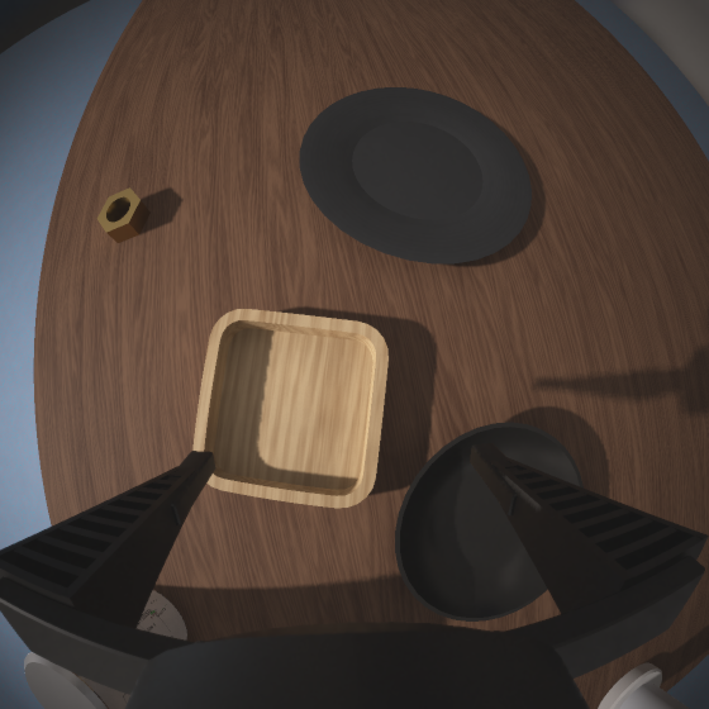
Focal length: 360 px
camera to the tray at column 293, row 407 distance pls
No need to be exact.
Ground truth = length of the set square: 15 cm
~23 cm

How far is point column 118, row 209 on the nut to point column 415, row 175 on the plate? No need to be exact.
~26 cm

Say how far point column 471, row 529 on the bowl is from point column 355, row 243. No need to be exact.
~22 cm

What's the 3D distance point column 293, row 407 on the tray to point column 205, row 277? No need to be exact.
~12 cm

